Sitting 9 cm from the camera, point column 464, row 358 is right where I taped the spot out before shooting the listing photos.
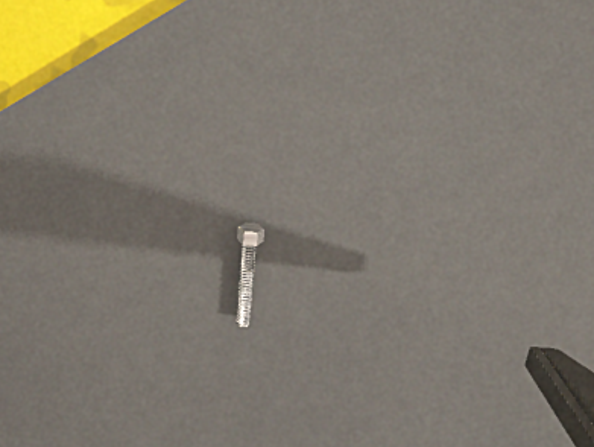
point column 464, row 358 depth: 9 cm.
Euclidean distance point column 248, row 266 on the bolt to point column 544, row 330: 5 cm.
